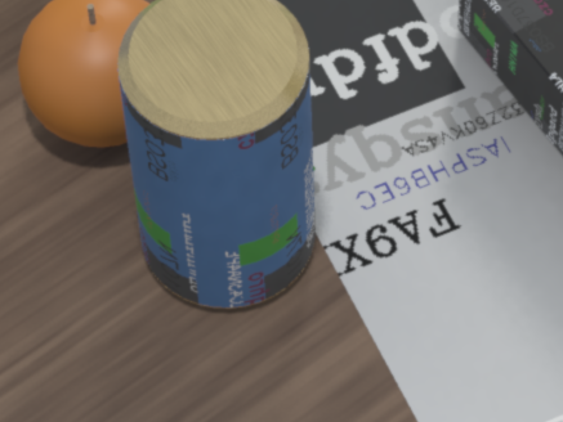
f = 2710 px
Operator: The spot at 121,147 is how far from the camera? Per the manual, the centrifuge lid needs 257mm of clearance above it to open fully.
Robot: About 1055mm.
